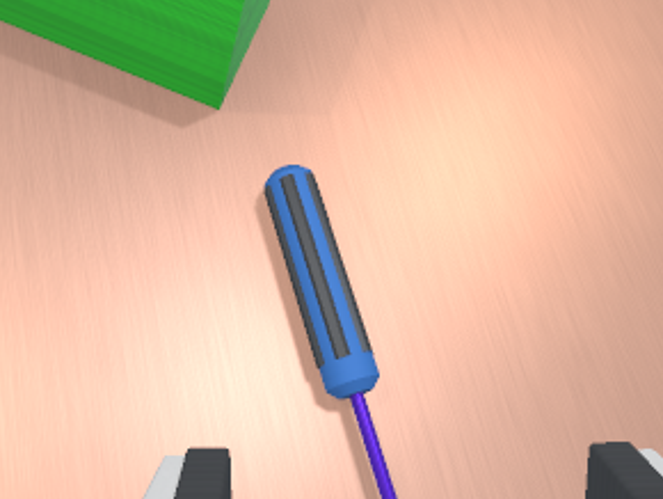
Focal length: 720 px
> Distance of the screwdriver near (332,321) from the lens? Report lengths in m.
approximately 0.21 m
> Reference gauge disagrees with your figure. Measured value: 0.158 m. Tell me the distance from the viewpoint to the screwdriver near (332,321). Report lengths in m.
0.158 m
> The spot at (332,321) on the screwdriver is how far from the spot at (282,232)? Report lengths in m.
approximately 0.025 m
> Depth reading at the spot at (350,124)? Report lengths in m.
approximately 0.195 m
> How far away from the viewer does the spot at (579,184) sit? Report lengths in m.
approximately 0.208 m
